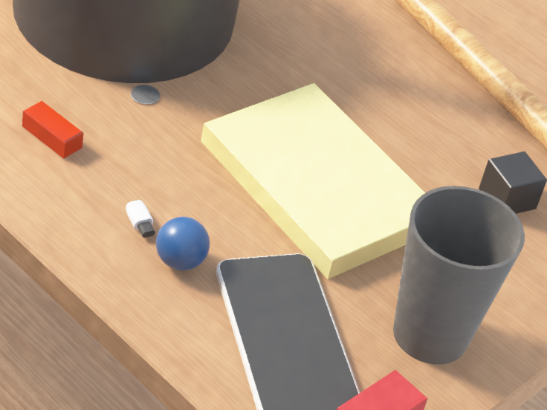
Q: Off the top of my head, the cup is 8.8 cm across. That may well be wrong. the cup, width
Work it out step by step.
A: Distance from the camera ≈ 109.6 cm
Edge pixels: (405, 250), (493, 299)
Span in the image = √((493 − 405)² + (299 − 250)²) = 101 px
Focal length ≈ 1600 px
True span = distance from the camera × span in the image / focal length = 109.6 × 101 / 1600 = 6.9 cm
